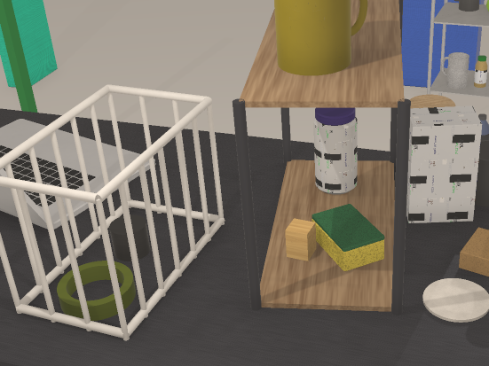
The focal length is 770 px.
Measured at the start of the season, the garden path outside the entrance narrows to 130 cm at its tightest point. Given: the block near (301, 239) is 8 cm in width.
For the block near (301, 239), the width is 8 cm.
